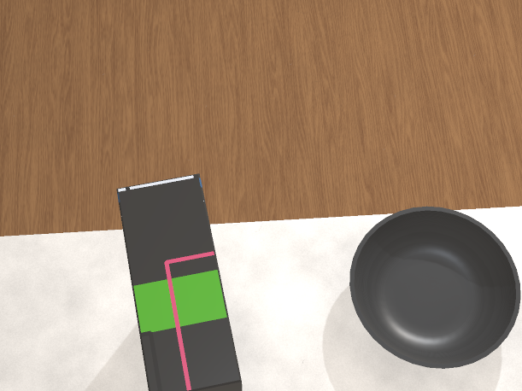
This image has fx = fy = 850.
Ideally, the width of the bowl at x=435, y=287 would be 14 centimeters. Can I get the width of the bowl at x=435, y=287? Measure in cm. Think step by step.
Depth ≈ 55.1 cm
Endpoints: (373, 226), (496, 348)
Apparent size = √((496 - 373)² + (348 - 226)²) = 173 px
Physical size = depth × apparent size / focal length = 55.1 × 173 / 850 = 11.2 cm
